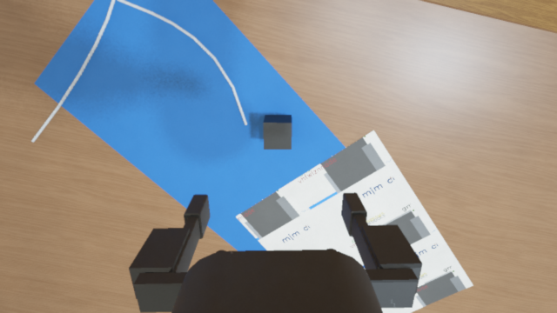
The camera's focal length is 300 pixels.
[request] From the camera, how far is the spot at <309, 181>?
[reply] about 384 mm
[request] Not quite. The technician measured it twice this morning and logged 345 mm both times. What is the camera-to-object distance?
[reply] 345 mm
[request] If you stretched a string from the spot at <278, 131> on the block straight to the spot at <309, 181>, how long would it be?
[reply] about 82 mm
